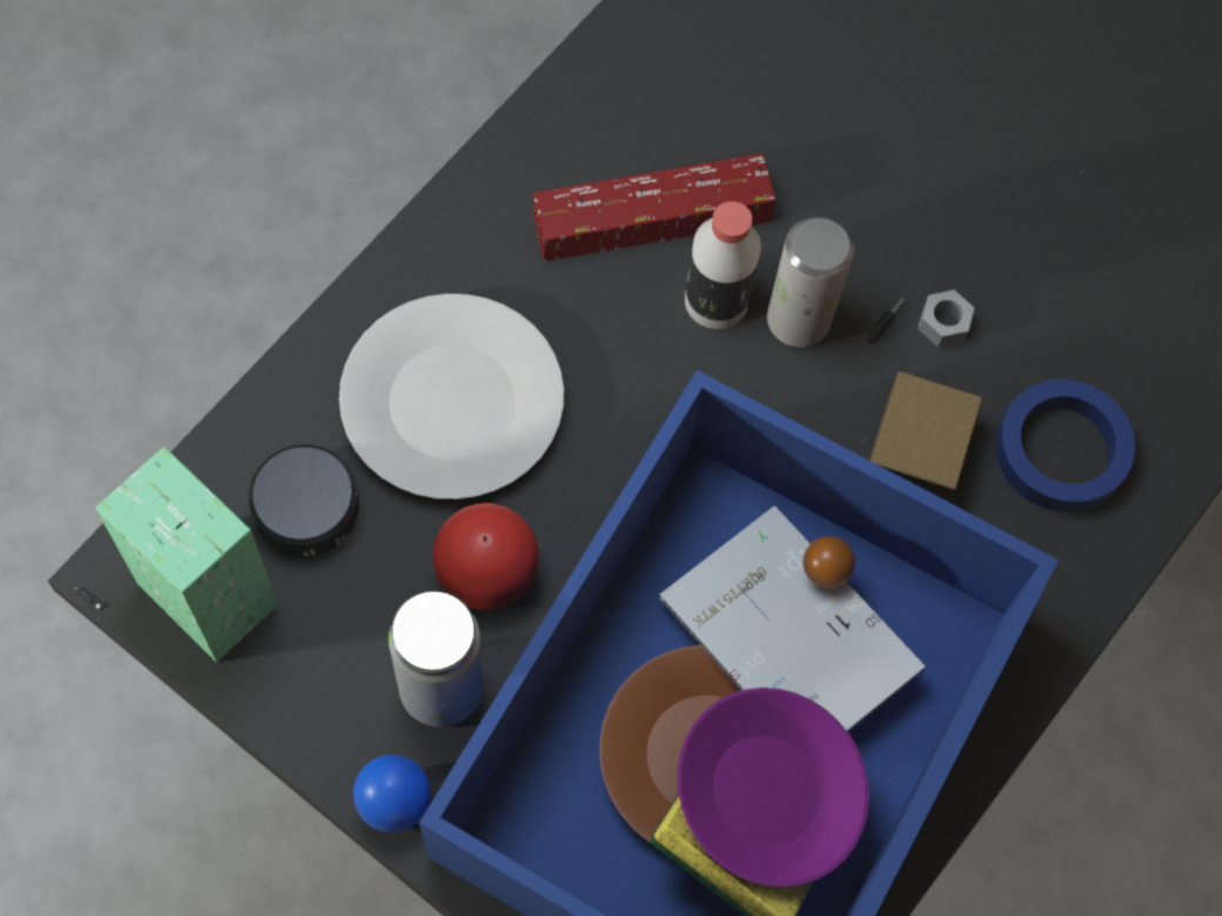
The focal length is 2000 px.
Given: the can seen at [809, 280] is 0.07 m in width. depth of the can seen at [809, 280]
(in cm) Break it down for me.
Real size ≈ 7.0 cm (your figure)
Opposite edges: (778, 271), (840, 291)
Apparent size = √((840 − 778)² + (291 − 271)²) = 65 px
Distance from the camera = focal length × real size ÷ apparent size = 2000 × 7.0 ÷ 65 = 215.4 cm
